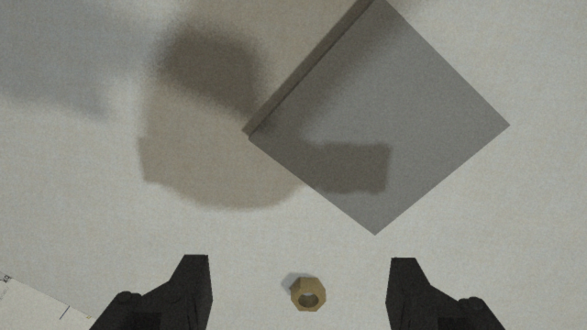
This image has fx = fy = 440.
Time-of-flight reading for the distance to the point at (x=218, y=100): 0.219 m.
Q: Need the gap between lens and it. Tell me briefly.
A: Depth: 0.219 m.
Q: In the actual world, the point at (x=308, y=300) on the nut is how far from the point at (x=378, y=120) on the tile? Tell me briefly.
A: Straight line: 0.13 m.
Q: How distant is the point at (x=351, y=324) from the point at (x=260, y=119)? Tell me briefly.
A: 0.16 m
